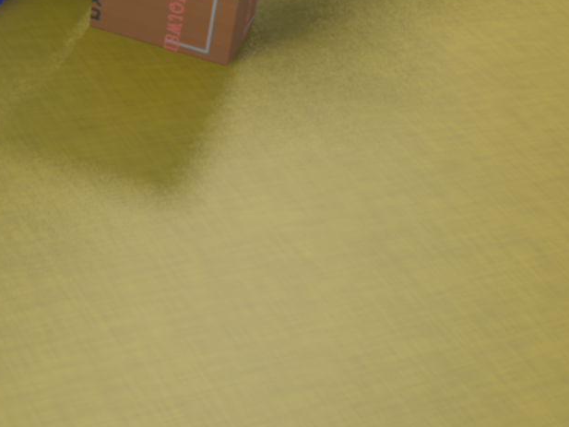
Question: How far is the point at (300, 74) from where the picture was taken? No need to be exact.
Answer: 95 centimeters

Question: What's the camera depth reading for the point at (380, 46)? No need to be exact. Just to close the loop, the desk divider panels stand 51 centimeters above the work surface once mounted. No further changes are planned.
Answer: 100 centimeters

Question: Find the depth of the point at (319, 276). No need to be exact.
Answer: 78 centimeters

